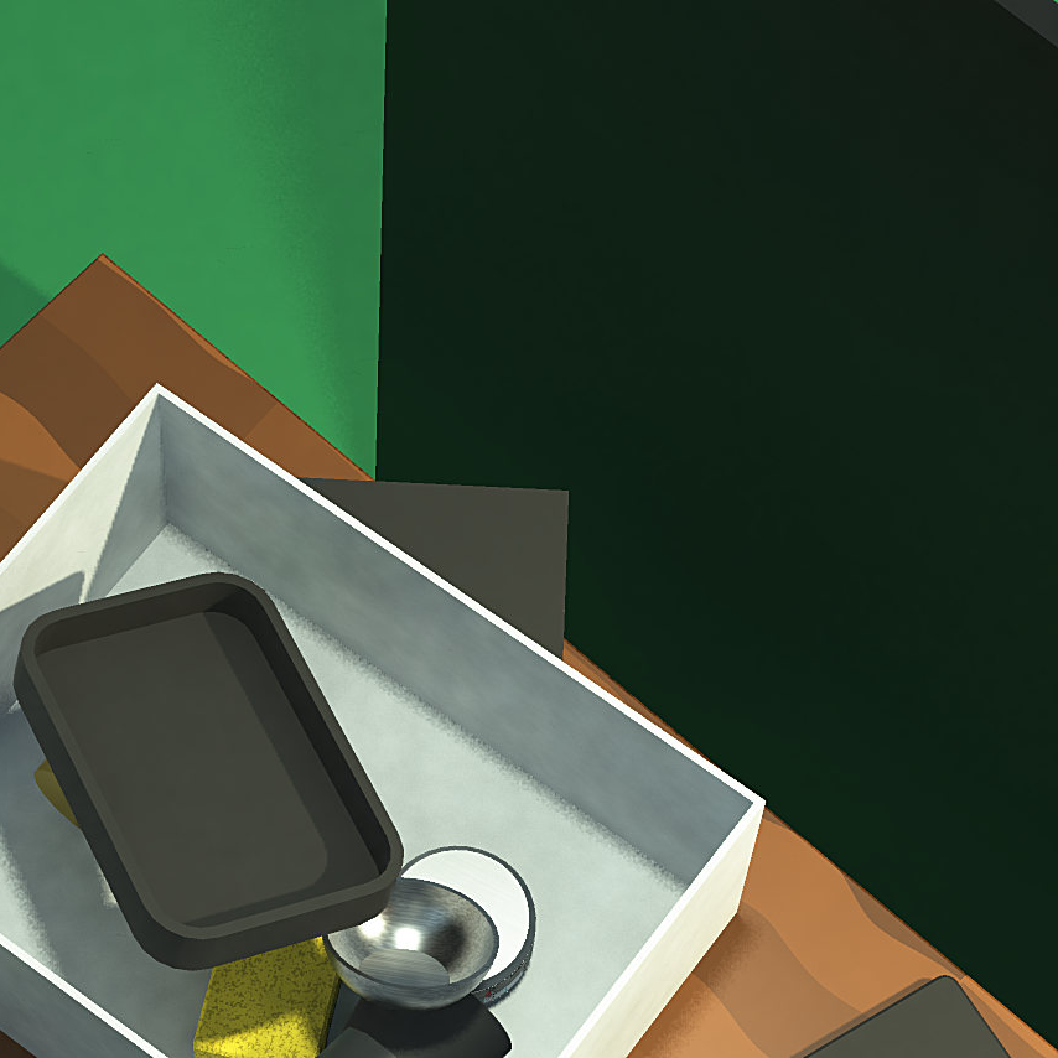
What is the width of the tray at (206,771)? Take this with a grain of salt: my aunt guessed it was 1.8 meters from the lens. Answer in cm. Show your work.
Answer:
Depth ≈ 221.8 cm
Edges: (81, 829), (329, 707)
Apparent size = √((329 - 81)² + (829 - 707)²) = 276 px
Focal length ≈ 4220 px
Physical size = depth · apparent size / focal length = 221.8 · 276 / 4220 = 14.5 cm
